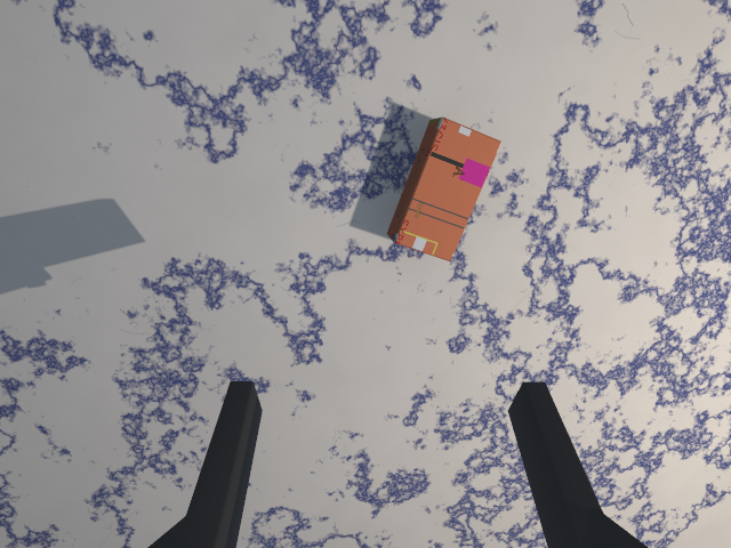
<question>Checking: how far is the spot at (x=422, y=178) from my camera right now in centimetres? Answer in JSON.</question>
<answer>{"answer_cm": 23.4}</answer>
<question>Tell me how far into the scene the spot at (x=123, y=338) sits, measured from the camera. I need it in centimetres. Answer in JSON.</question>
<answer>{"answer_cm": 27.3}</answer>
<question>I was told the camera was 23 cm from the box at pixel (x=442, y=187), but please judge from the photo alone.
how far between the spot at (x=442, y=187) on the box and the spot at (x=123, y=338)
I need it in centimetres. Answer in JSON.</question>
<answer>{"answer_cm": 23.3}</answer>
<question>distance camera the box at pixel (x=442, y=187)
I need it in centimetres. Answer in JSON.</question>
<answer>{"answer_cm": 23.7}</answer>
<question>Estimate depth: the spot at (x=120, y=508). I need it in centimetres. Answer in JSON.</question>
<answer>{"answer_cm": 31.4}</answer>
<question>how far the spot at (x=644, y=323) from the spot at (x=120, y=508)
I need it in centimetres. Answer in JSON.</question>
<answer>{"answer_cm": 43.7}</answer>
